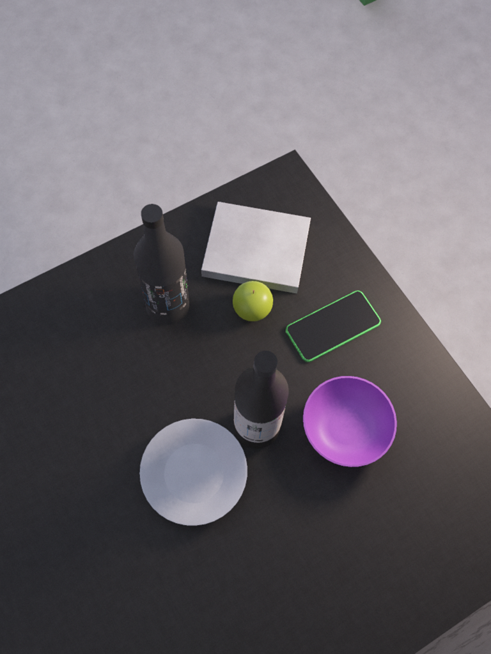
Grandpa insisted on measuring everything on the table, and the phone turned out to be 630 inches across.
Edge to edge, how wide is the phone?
630 inches can't be right. It looks like about 3 inches.
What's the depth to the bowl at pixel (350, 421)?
About 47.7 inches
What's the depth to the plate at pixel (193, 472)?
About 46.2 inches
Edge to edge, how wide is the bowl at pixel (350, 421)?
About 5.9 inches
